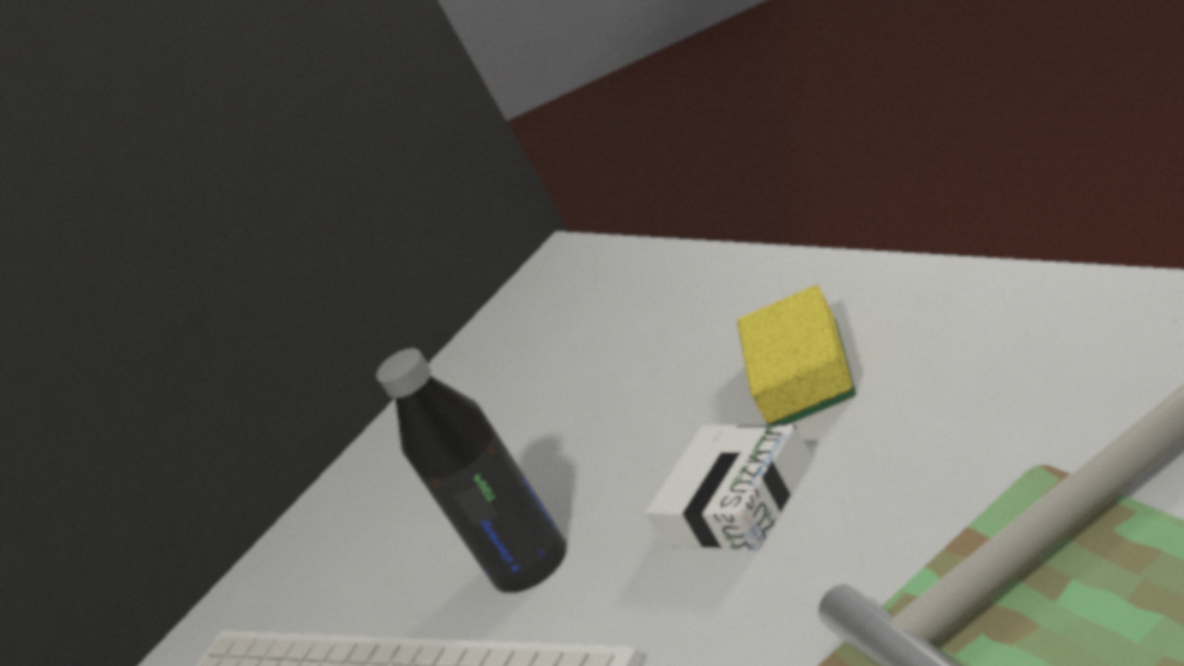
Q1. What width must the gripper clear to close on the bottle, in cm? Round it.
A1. 5

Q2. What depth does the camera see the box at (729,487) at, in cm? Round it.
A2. 118

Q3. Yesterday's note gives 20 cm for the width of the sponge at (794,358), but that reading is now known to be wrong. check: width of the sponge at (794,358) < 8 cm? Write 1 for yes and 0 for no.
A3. 1

